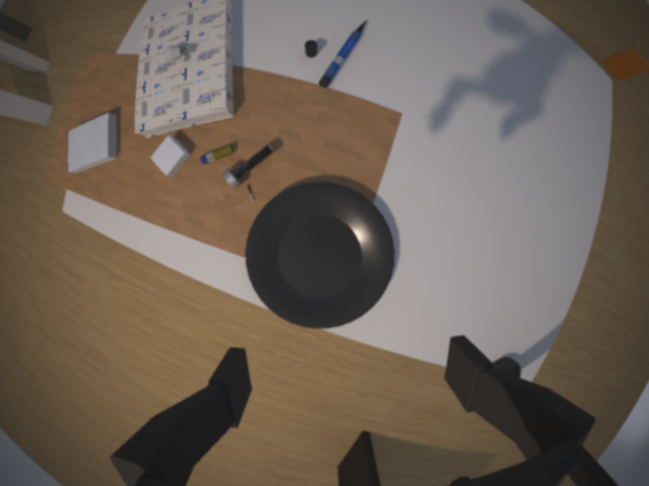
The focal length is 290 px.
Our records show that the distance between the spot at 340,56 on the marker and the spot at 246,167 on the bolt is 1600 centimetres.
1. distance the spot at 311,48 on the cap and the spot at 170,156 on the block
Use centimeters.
Roughly 26.1 centimetres.
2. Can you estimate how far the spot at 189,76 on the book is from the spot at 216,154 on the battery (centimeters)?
approx 13.4 centimetres
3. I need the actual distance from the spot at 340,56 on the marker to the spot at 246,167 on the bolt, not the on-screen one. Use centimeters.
That 1600 centimetres doesn't fit this picture. I'd estimate 21.8 centimetres.
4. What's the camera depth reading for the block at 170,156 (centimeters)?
Close to 37 centimetres.
